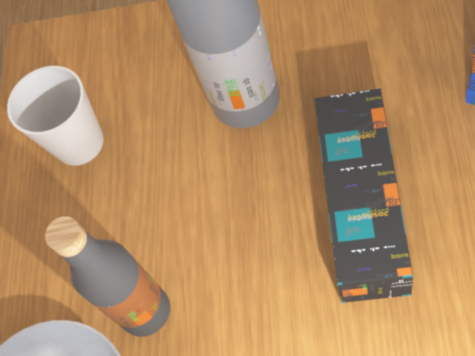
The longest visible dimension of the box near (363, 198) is 225 millimeters.
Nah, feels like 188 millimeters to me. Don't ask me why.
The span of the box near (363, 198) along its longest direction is 225 millimeters.
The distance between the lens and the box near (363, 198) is 759 millimeters.
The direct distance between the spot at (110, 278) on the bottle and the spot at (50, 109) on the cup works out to 318 millimeters.
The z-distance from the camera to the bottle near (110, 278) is 673 millimeters.
